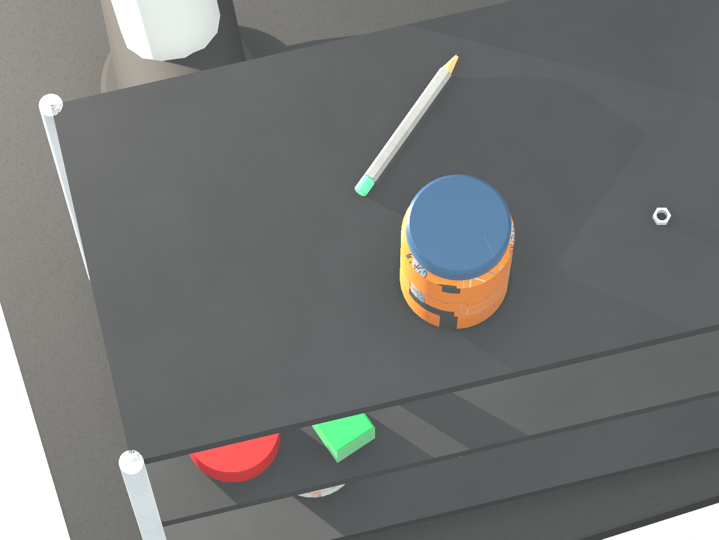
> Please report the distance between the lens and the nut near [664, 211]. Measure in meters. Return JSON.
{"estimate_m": 1.89}
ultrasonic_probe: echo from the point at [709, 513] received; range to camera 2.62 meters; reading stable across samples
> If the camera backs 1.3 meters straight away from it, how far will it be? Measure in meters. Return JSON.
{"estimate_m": 3.92}
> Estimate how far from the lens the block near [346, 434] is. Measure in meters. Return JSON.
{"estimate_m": 1.81}
